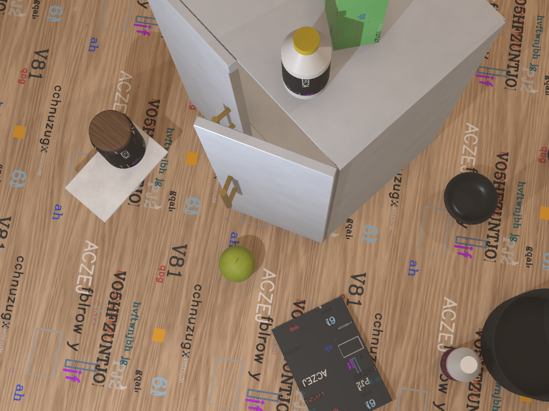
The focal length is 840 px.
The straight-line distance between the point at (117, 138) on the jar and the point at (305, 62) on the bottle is 60cm.
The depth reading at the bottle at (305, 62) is 97cm.
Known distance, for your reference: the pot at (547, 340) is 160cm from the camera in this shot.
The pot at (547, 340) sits 160cm from the camera.
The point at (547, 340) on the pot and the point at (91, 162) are 94cm apart.
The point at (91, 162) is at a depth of 162cm.
